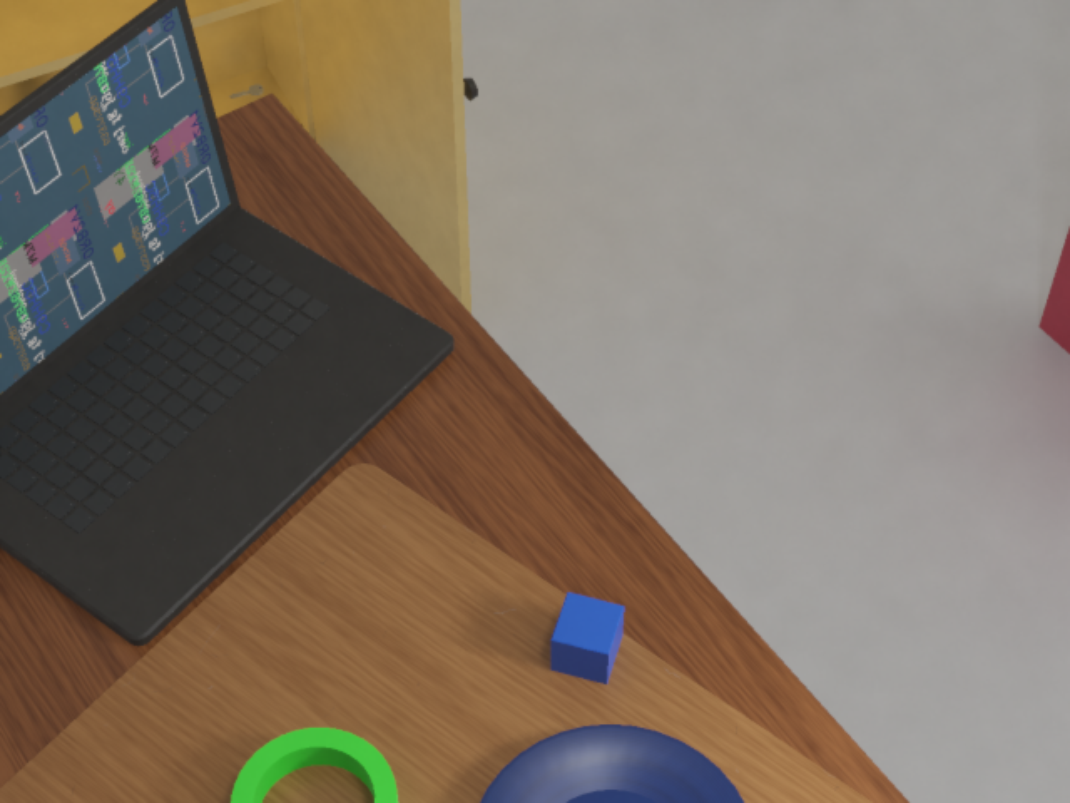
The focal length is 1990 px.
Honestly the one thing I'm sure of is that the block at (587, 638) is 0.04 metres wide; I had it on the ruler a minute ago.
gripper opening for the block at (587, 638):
0.04 metres
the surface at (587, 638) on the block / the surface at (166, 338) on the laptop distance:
0.4 metres
